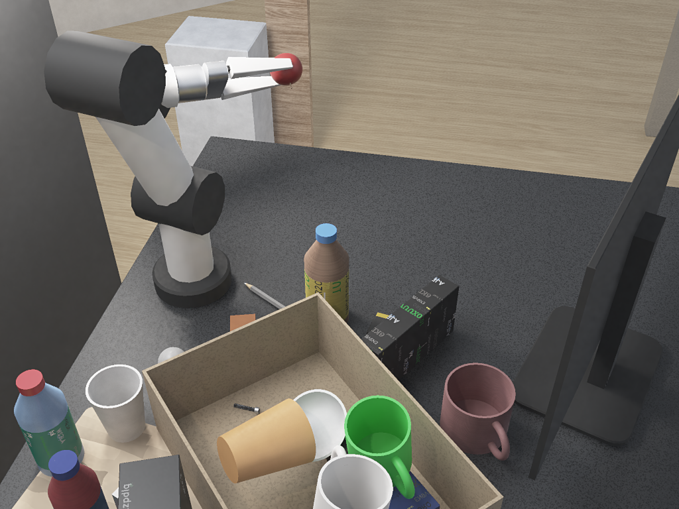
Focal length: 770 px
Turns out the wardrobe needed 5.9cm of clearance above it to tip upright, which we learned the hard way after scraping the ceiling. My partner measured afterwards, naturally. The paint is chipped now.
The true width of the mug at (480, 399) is 8.8cm.
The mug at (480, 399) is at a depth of 108cm.
